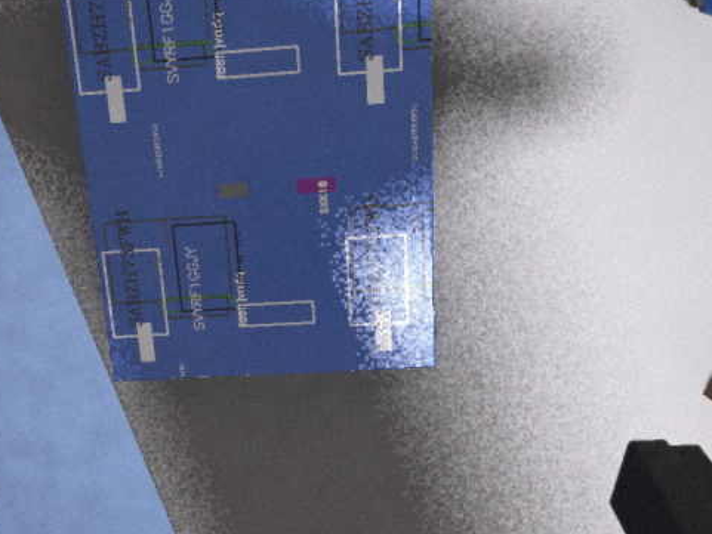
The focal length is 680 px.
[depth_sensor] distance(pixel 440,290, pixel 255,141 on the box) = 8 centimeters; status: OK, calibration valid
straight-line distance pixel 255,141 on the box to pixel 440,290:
8 centimeters
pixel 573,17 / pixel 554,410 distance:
13 centimeters
